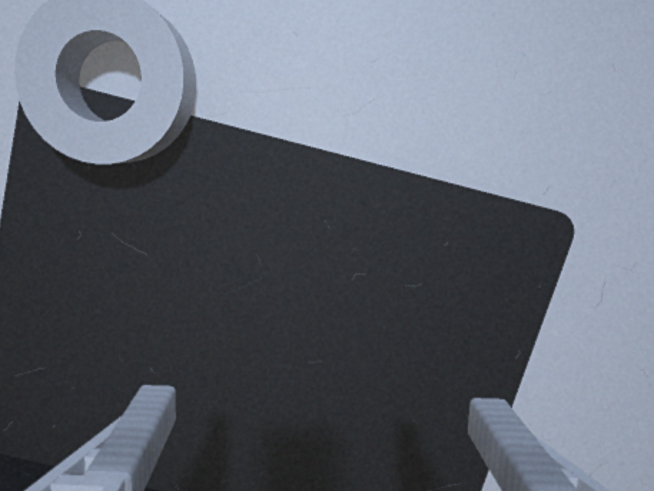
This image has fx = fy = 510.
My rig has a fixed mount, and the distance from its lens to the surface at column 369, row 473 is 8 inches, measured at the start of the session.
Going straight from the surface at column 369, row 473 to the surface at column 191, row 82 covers 6 inches.
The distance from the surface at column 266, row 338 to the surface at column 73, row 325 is 3 inches.
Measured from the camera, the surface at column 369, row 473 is 8 inches away.
